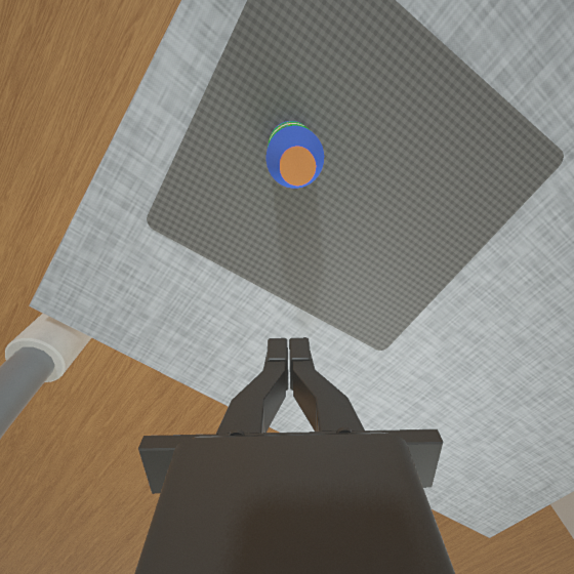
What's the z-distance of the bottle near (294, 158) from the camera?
286 millimetres
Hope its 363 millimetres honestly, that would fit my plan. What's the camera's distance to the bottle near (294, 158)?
286 millimetres
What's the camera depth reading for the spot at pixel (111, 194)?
458 millimetres
